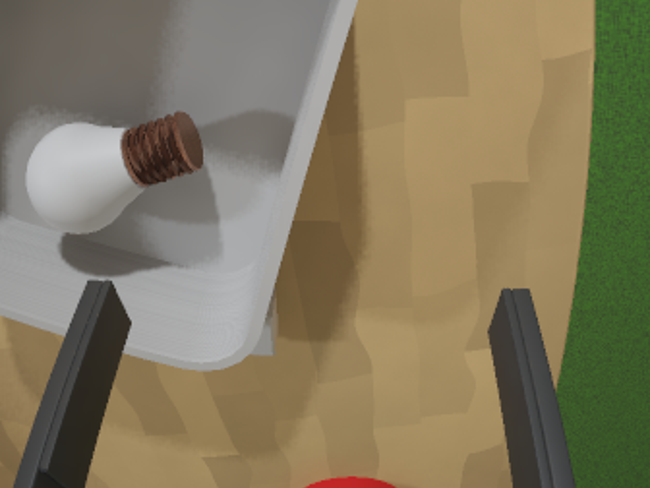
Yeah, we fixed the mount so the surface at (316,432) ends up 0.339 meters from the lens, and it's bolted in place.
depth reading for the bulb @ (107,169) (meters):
0.196
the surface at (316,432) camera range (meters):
0.339
